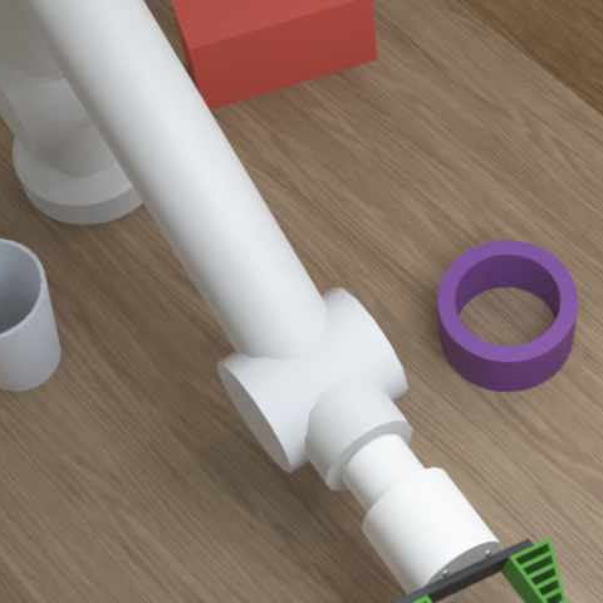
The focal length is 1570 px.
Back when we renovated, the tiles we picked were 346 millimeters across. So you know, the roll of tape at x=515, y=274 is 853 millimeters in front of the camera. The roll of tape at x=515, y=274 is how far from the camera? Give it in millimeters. 853 millimeters
